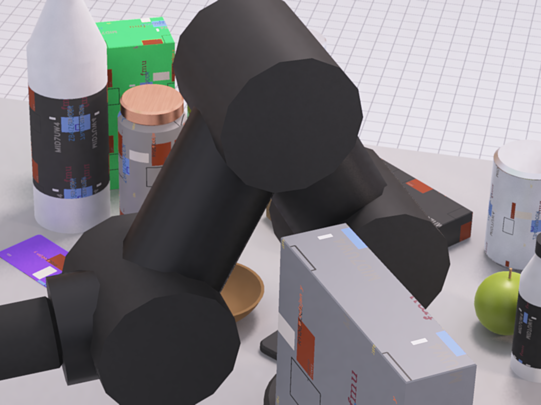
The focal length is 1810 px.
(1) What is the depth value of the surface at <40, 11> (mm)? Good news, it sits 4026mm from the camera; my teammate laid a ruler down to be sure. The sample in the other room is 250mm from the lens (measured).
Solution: 4026
